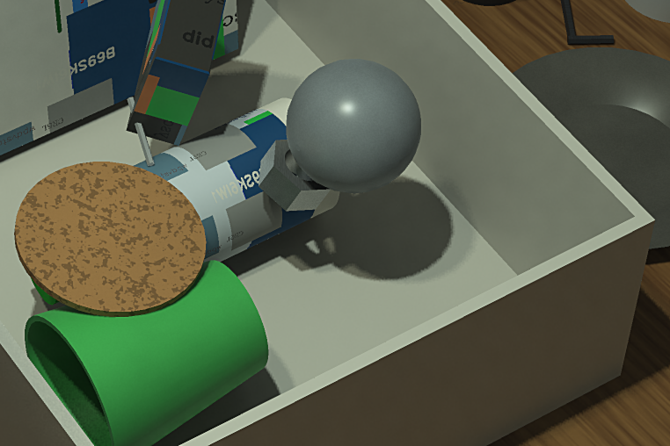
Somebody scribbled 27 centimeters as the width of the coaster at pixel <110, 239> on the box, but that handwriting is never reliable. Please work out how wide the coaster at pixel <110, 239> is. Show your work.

Distance from the camera ~ 137.4 cm
Edges: (15, 225), (204, 252)
Size in pixels = sqrt((204 - 15)**2 + (252 - 225)**2) = 191 px
Focal length ~ 2850 px
True size = distance from the camera * size in pixels / focal length = 137.4 * 191 / 2850 = 9.2 cm
